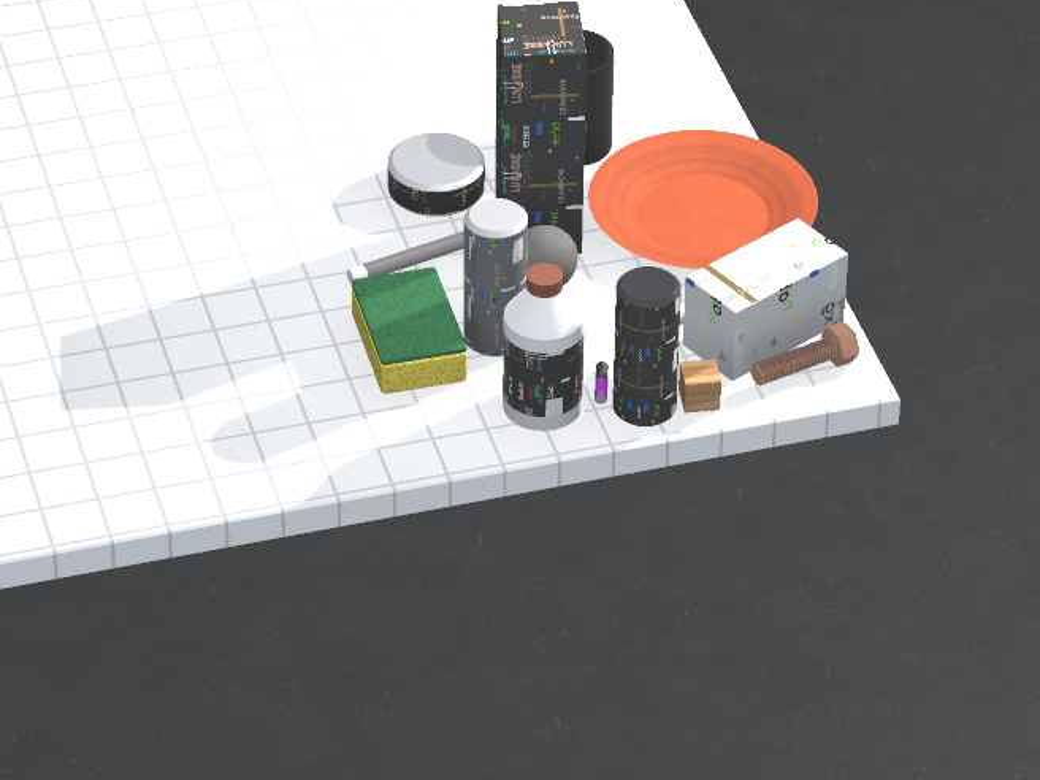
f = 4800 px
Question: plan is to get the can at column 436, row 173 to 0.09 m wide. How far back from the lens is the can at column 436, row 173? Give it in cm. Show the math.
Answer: Physical size ≈ 8.4 cm
Opposite edges: (387, 174), (484, 174)
Apparent size = 484 − 387 = 97 px
Depth = focal length × physical size ÷ apparent size = 4800 × 8.4 ÷ 97 = 415.7 cm
